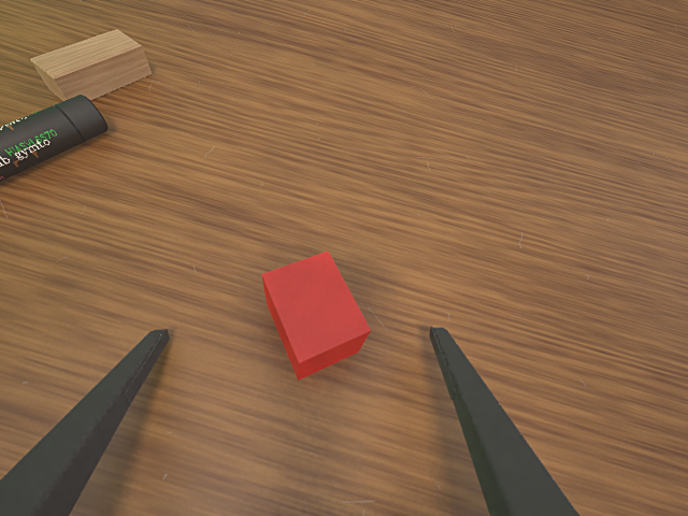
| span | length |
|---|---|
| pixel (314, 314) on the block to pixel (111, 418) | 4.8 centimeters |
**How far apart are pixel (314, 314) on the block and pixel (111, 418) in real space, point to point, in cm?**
4.8 centimeters

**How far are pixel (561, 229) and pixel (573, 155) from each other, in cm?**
5.1 centimeters

